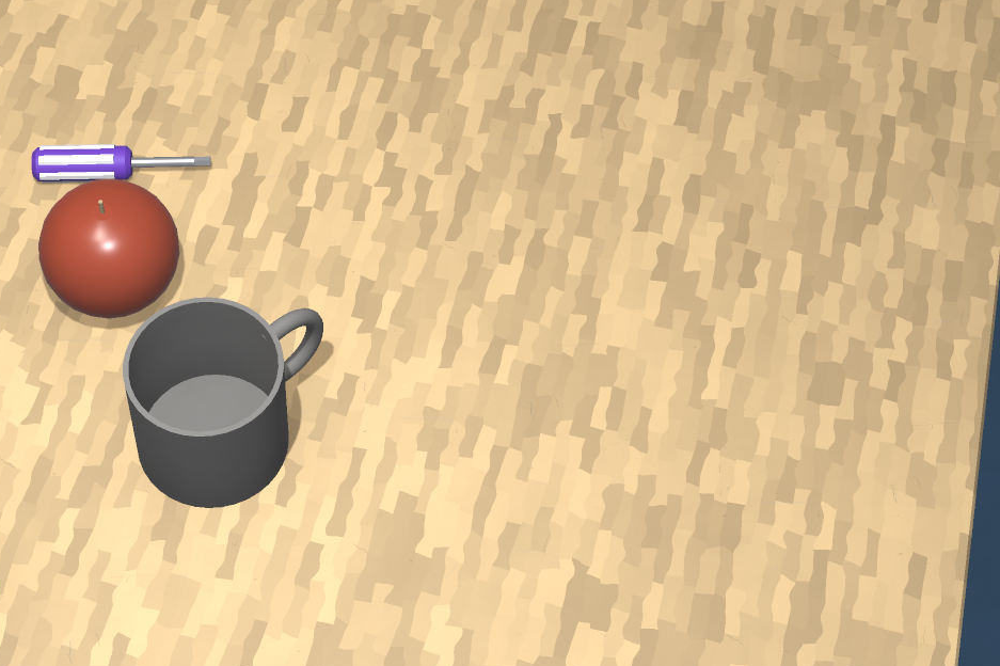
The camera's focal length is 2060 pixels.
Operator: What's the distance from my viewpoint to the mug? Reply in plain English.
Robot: The depth is 119.4 centimeters.
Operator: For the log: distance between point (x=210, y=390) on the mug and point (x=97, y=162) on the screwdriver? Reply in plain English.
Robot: They're about 16.9 centimeters apart.
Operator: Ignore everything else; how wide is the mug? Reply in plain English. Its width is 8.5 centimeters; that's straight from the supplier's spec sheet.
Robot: It's 8.5 centimeters, as stated.
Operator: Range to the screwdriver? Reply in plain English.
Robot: 117.3 centimeters.
